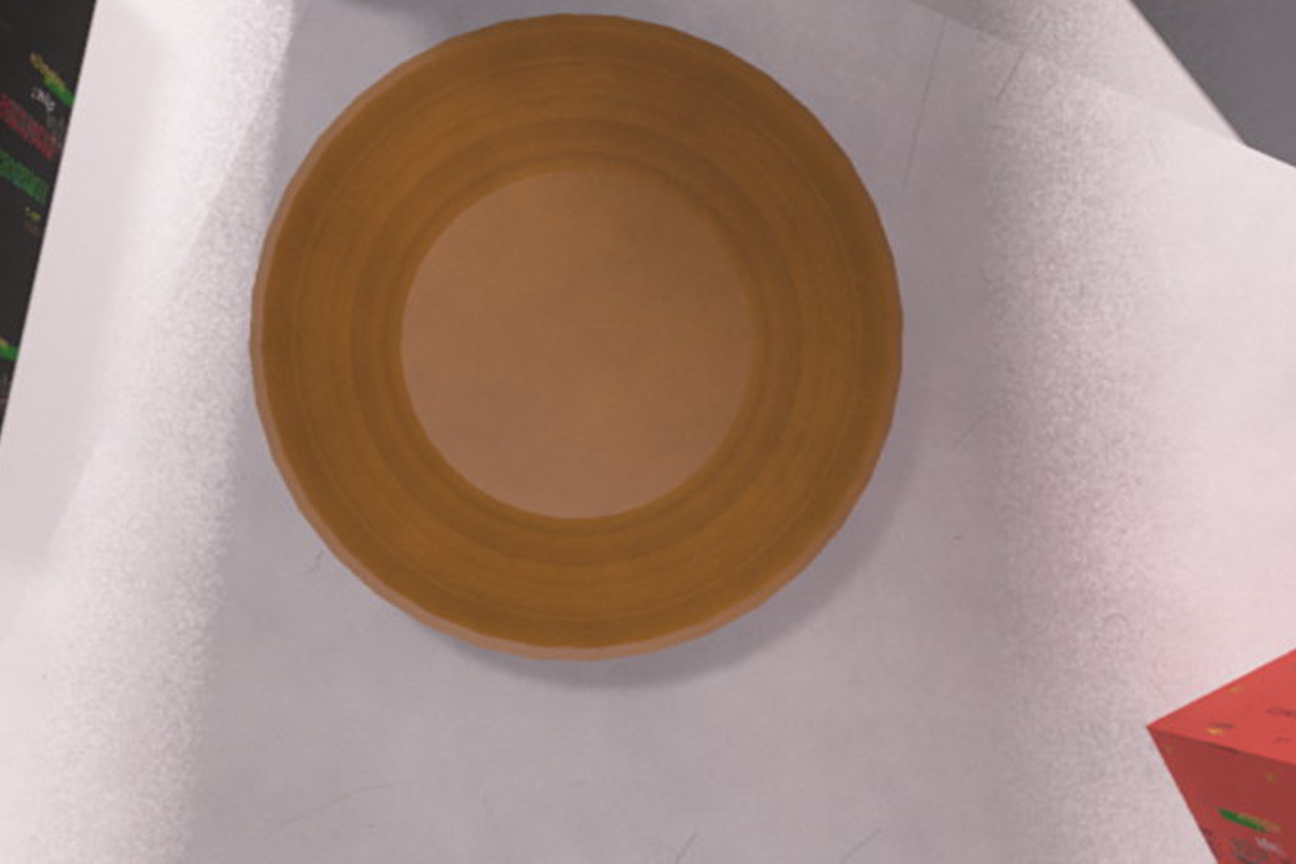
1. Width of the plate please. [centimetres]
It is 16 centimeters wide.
16 centimeters
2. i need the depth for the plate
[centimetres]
45 centimeters
